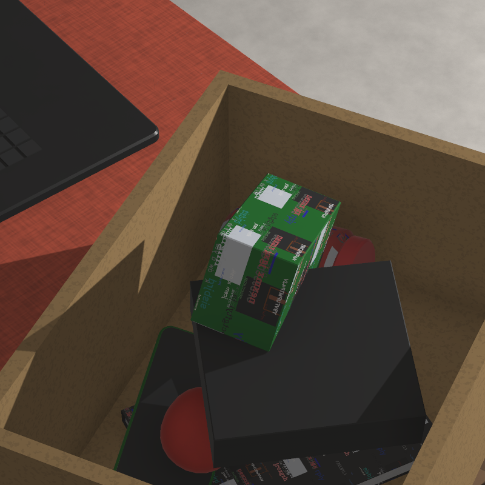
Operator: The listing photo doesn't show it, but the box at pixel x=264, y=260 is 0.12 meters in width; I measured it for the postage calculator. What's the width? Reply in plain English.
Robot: The span of the box at pixel x=264, y=260 from edge to edge is 0.12 meters.
